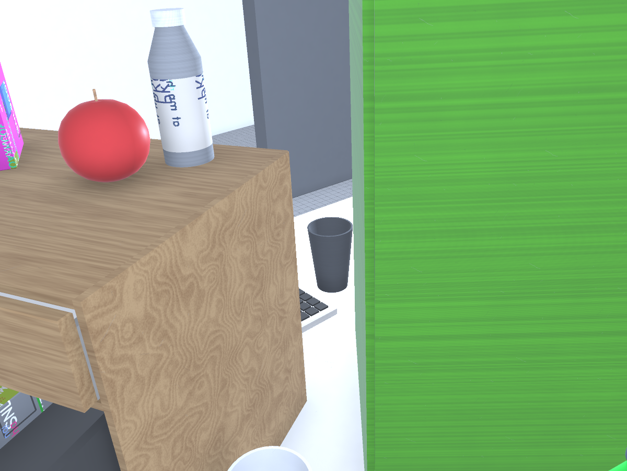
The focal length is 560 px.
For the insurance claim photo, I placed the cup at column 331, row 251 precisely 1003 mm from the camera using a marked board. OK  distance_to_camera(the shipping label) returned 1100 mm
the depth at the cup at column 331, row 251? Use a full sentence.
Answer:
The camera depth at the cup at column 331, row 251 is 1003 mm.
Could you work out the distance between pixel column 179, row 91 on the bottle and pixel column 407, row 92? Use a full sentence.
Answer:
From pixel column 179, row 91 on the bottle to pixel column 407, row 92 it is 261 mm.
